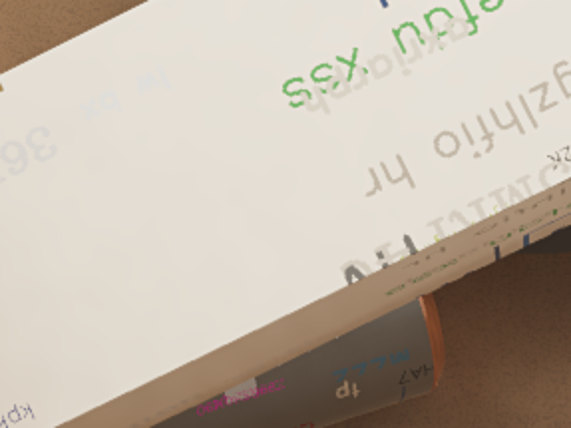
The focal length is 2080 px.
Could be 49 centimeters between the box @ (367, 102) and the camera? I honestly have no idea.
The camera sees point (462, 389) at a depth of 61.8 centimeters.
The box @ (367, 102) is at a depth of 42.8 centimeters.
